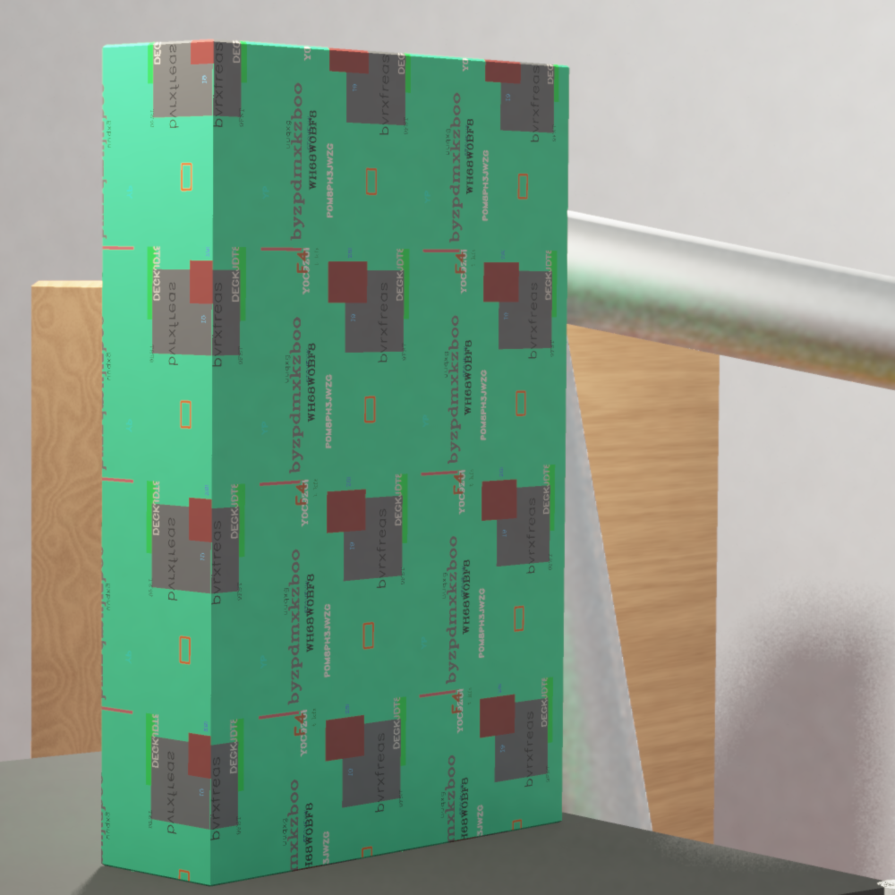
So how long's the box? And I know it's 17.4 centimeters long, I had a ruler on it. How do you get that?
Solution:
True size ~ 17.4 cm (given)
No estimate is needed, so the answer is 17.4 cm.
